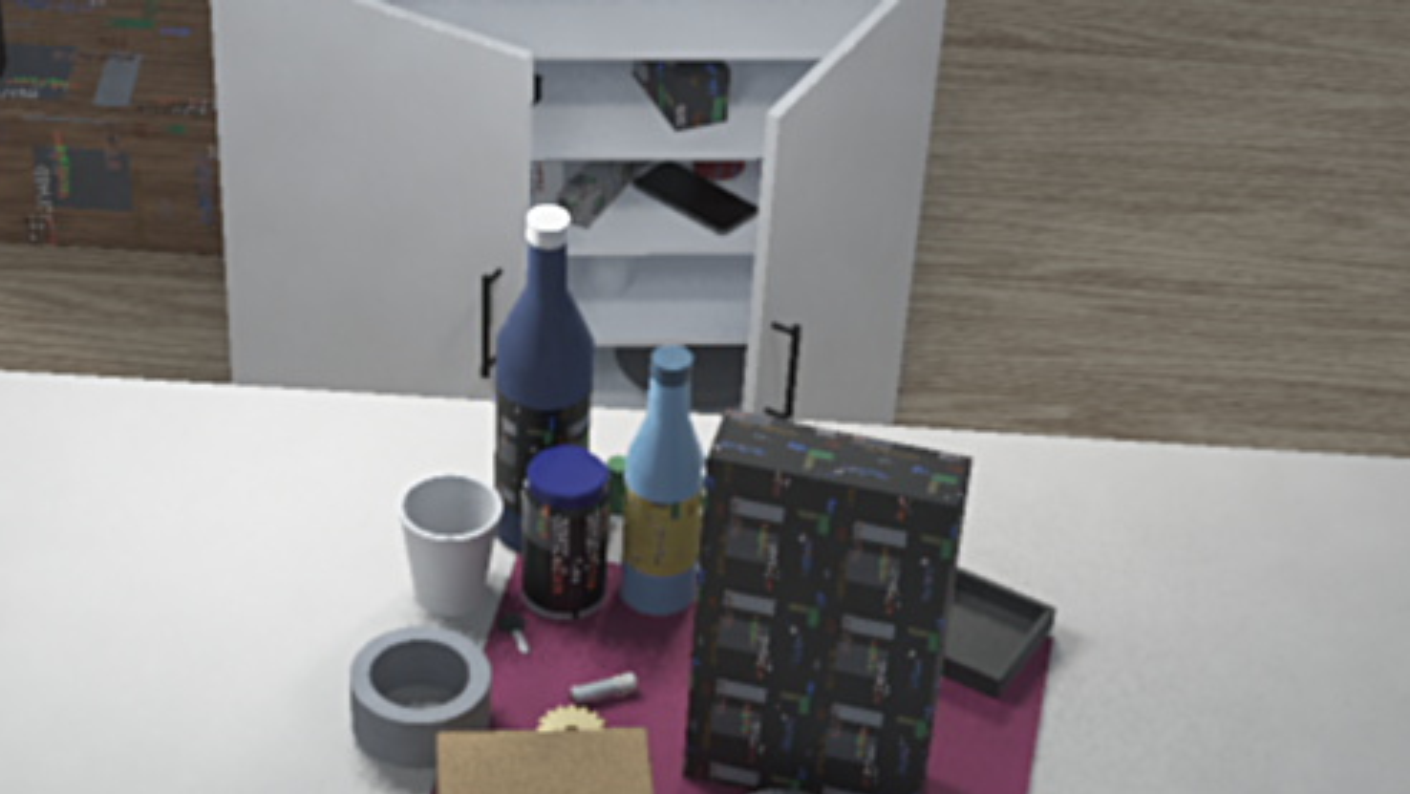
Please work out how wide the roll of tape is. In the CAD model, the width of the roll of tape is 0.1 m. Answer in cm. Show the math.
True size ~ 10.0 cm (given)
So the width is 10.0 cm.
